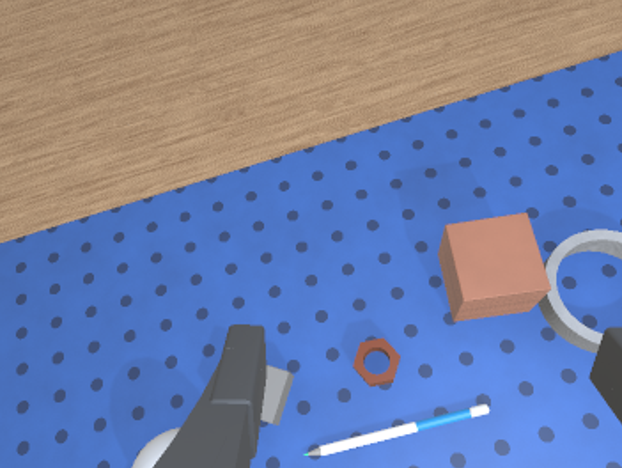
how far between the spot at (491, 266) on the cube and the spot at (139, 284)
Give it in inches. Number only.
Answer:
12
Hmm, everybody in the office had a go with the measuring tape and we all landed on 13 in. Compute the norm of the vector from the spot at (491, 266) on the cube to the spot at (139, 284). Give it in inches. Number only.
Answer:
13
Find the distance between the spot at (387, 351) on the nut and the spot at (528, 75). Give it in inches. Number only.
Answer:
65
